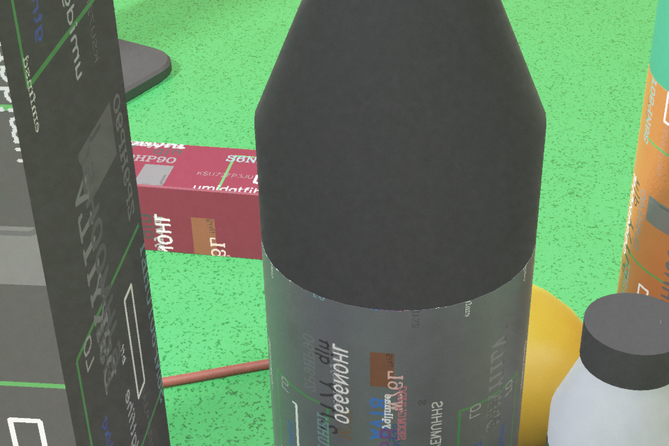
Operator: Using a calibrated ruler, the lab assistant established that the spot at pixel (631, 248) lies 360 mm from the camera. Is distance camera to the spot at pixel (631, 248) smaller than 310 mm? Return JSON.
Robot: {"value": false}
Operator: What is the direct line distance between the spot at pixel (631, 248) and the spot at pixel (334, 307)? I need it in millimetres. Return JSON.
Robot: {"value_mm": 150}
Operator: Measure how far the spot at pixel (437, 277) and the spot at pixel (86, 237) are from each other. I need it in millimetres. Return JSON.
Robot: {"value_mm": 81}
